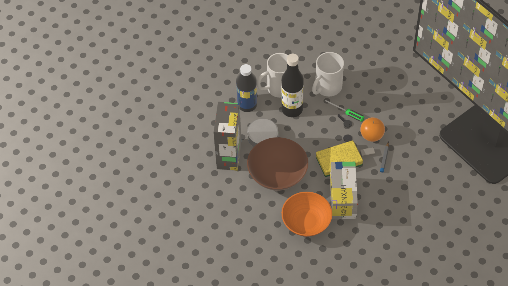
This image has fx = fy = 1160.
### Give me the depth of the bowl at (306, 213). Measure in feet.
10 feet

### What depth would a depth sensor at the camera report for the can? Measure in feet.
10.4 feet

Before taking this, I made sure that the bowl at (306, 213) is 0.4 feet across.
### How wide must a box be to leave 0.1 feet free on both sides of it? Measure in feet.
0.6 feet

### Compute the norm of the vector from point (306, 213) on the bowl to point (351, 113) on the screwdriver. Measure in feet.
1 foot

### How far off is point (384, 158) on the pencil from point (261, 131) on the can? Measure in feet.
1 foot

